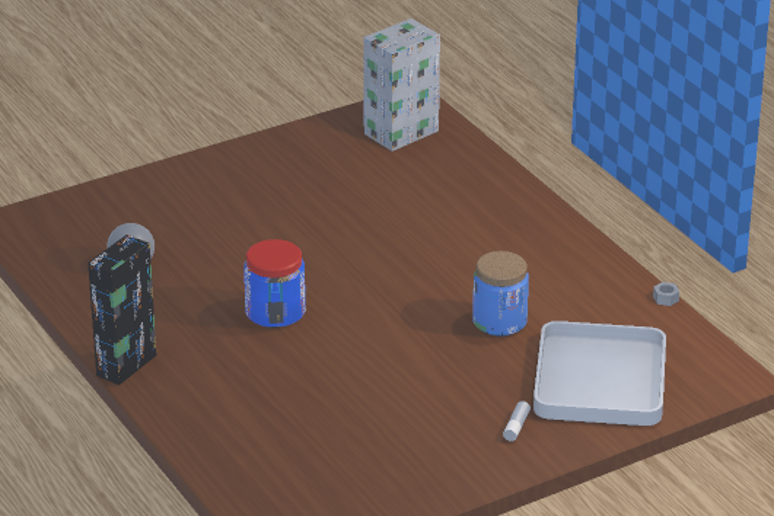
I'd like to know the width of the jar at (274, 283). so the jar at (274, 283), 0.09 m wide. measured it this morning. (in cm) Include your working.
Physical size = 9.0 cm (given)
There's nothing to calculate: the width is 9.0 cm.
